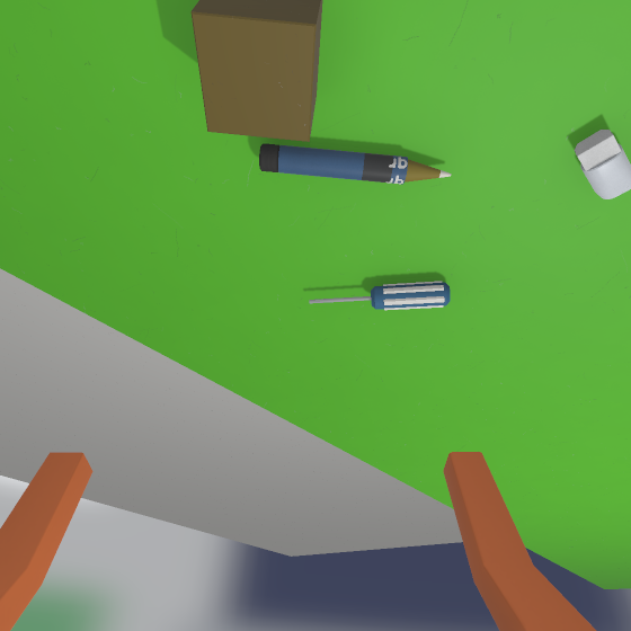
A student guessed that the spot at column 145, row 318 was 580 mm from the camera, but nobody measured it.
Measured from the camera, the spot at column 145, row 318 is 406 mm away.
